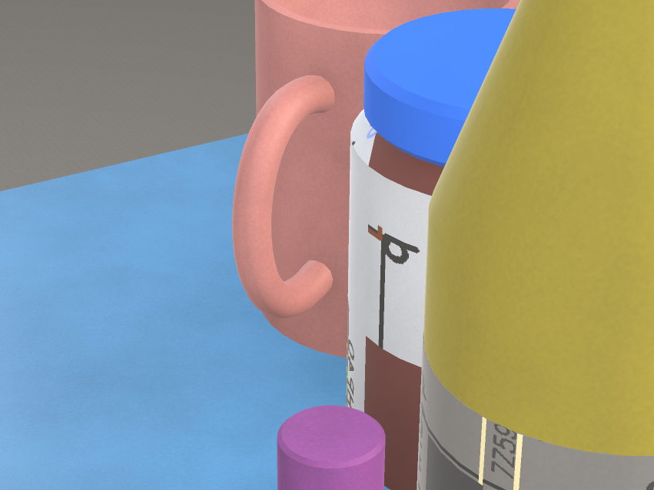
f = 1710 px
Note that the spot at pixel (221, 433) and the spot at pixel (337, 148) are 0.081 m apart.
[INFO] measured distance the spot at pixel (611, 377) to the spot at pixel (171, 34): 2.949 m
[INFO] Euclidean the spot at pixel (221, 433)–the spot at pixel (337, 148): 0.081 m
